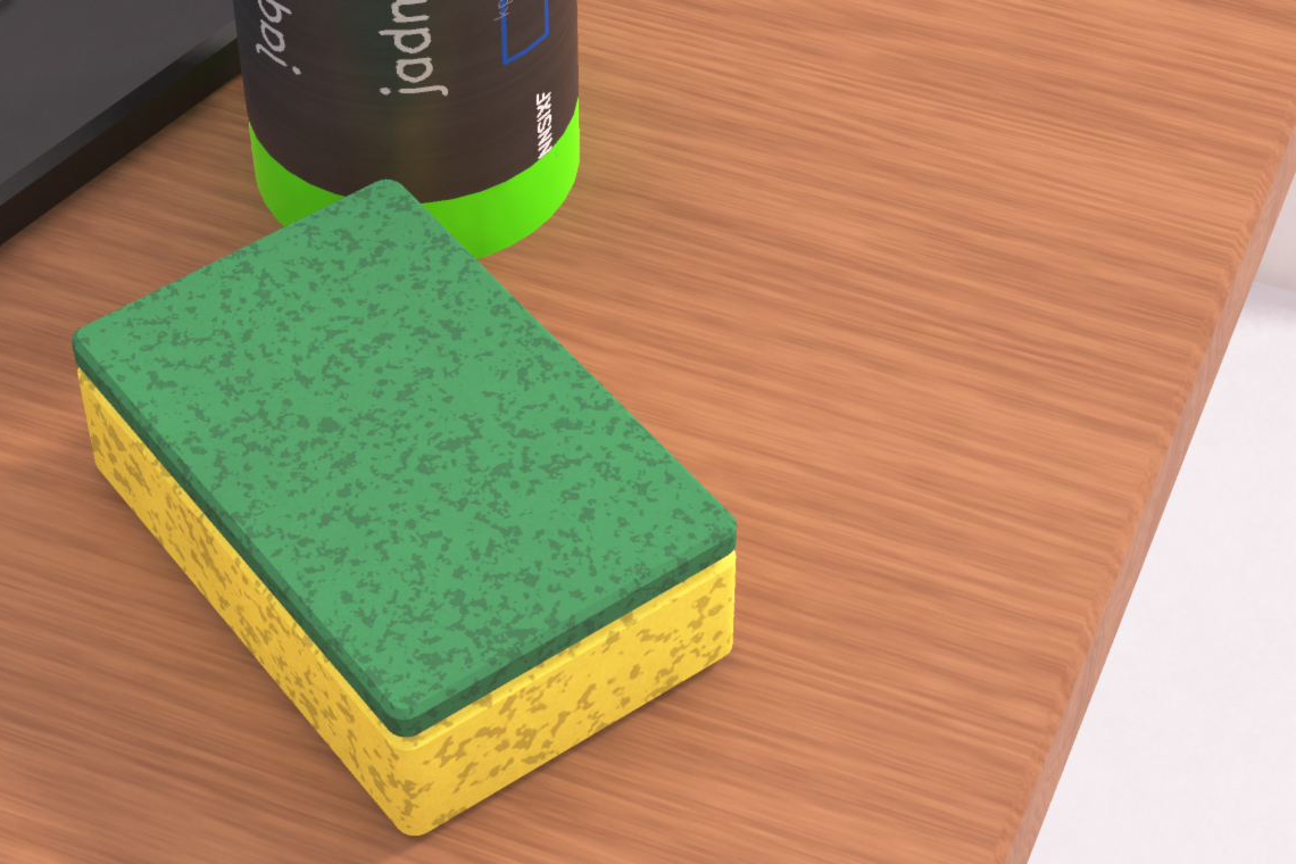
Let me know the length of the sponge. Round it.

9 cm

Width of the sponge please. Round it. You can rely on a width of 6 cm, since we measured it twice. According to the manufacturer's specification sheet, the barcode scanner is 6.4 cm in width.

6 cm

